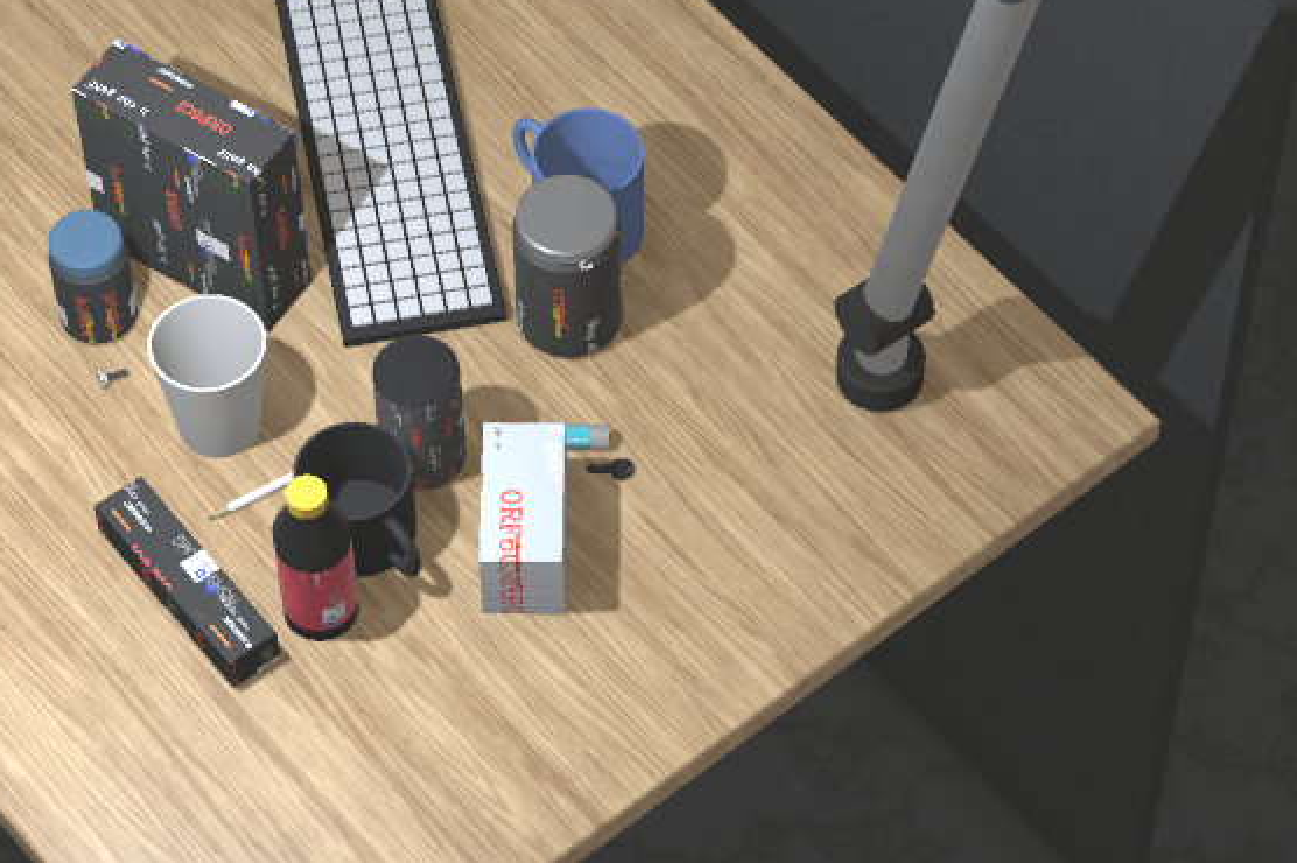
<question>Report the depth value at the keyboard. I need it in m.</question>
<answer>3.54 meters</answer>
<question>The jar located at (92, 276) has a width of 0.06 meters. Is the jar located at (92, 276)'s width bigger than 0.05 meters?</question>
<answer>yes</answer>
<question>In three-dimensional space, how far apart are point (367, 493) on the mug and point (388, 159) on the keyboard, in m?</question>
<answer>0.33 meters</answer>
